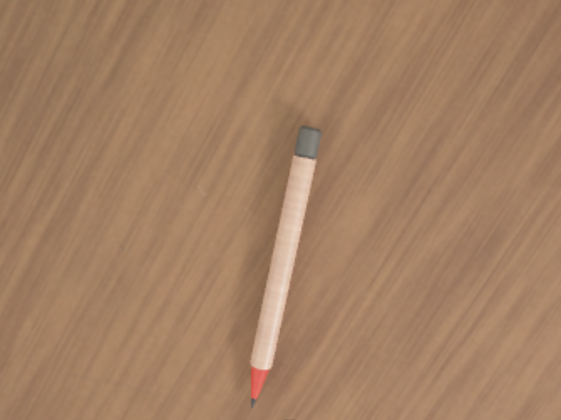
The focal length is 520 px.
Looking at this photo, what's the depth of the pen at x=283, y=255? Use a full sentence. The camera depth at the pen at x=283, y=255 is 185 mm.
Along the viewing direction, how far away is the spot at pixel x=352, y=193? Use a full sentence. The distance between the lens and the spot at pixel x=352, y=193 is 188 mm.
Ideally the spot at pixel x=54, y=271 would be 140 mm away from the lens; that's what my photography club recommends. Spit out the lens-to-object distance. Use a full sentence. Relative to the camera, the spot at pixel x=54, y=271 sits at a depth of 198 mm.
